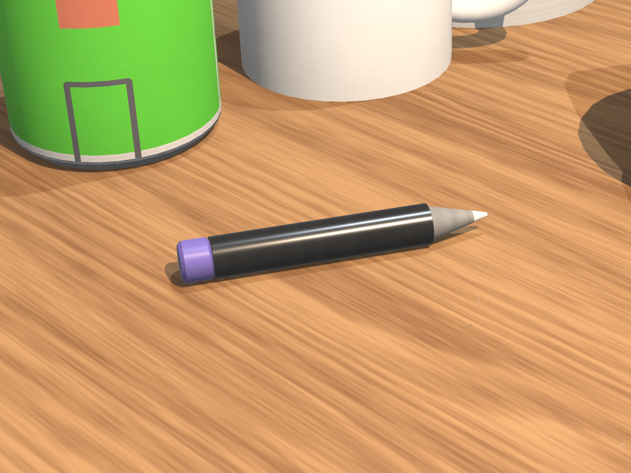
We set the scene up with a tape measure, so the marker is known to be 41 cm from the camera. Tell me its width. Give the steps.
Depth = 41.0 cm, as given
Opposite edges: (329, 218), (336, 259)
Apparent size = sqrt((336 - 329)^2 + (259 - 218)^2) = 42 px
Focal length ≈ 1300 px
Actual size = depth * apparent size / focal length = 41.0 * 42 / 1300 = 1.3 cm
